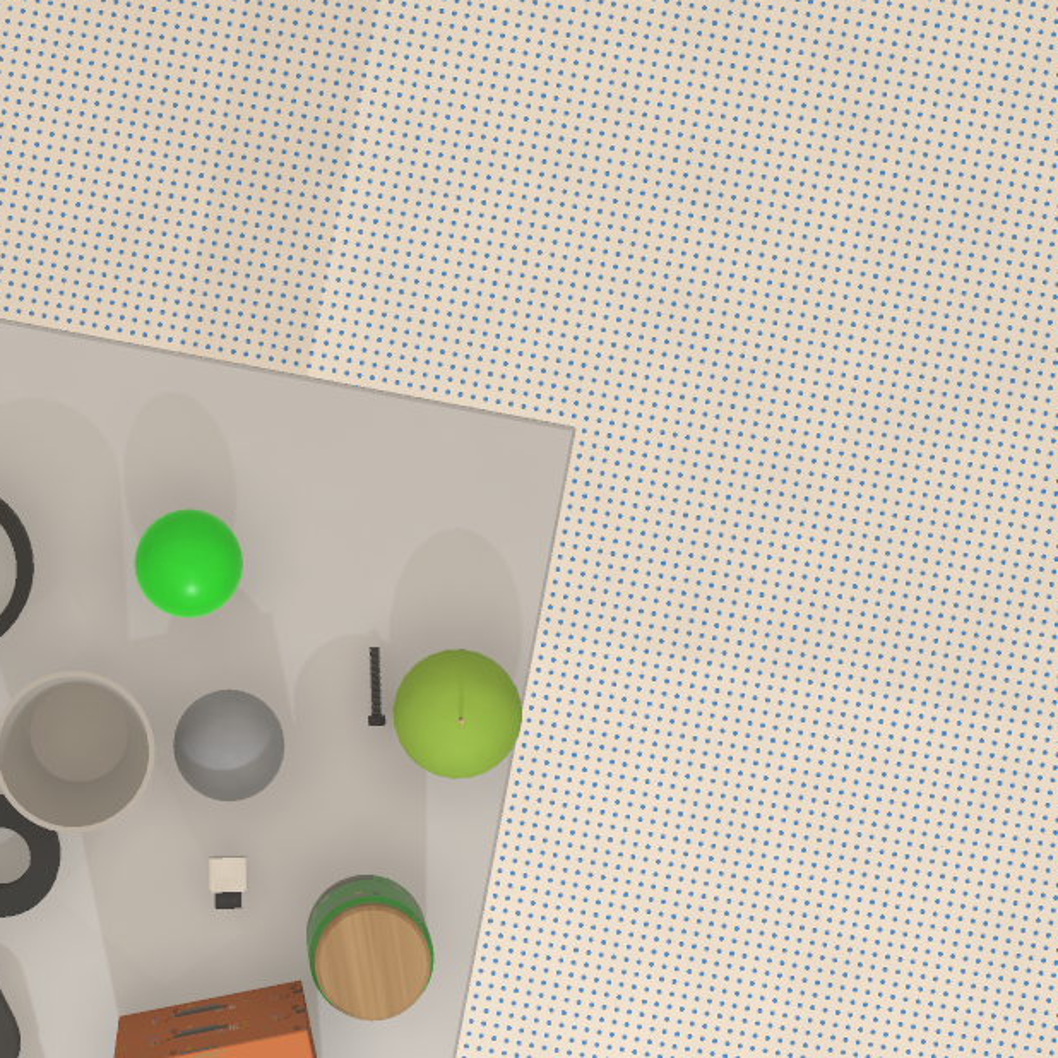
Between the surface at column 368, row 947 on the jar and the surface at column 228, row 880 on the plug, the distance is 0.12 metres.
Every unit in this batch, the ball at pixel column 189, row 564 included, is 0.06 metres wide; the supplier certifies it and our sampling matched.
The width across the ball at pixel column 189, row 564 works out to 0.06 metres.
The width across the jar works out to 0.07 metres.
